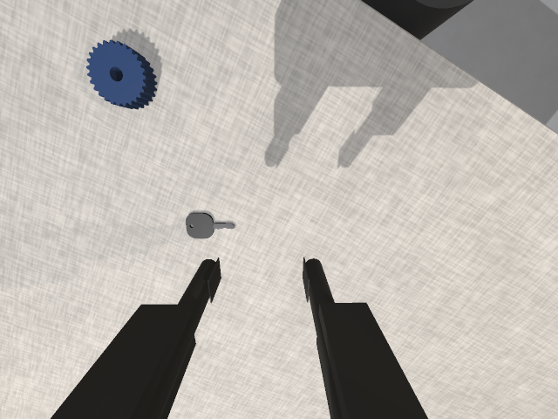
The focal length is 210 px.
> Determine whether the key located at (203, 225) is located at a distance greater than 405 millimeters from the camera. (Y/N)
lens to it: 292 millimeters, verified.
N
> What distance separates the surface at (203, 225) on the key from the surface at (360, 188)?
approx. 218 millimeters
